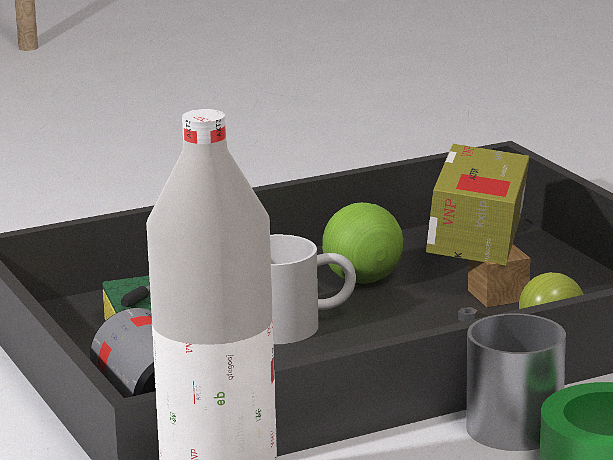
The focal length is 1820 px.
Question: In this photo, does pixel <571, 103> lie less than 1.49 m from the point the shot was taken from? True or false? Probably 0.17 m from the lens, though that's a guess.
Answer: False

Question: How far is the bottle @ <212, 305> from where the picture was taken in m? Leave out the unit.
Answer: 1.28

